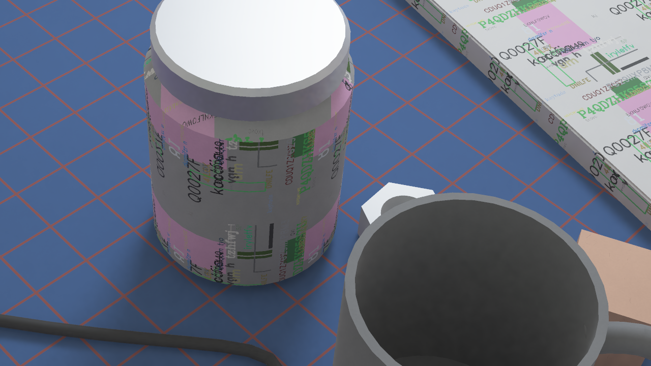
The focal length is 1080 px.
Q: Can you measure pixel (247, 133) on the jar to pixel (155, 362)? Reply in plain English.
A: About 9.9 cm.
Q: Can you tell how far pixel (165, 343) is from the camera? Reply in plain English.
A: 40.4 cm.
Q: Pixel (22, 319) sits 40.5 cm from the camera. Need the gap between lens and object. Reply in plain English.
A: Depth: 40.5 cm.
